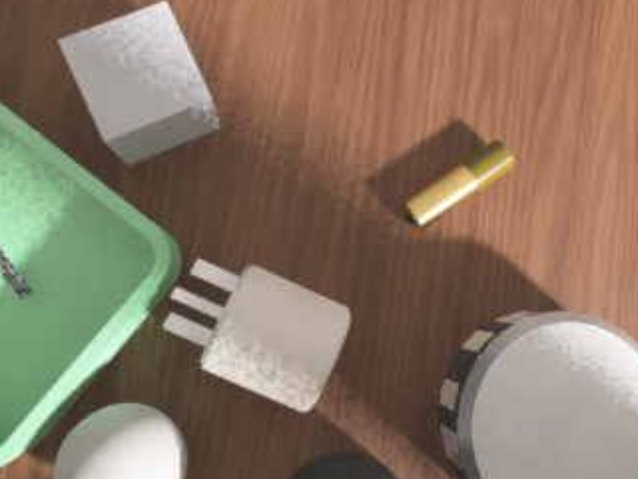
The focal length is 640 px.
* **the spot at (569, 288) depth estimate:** 27 cm.
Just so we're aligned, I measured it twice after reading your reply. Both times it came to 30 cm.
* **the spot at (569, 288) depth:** 30 cm.
